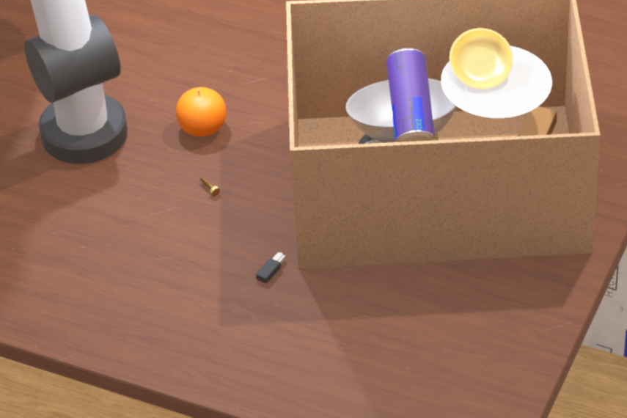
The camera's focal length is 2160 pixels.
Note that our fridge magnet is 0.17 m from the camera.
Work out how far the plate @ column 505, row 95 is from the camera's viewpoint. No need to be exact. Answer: 3 m
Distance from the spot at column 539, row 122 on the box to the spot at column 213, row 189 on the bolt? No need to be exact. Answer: 0.5 m
